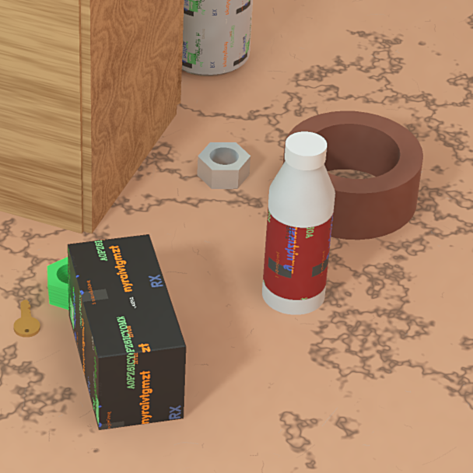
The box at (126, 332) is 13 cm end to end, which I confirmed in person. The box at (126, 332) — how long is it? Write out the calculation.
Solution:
True size = 13.0 cm (your figure)
There's nothing to calculate: the length is 13.0 cm.
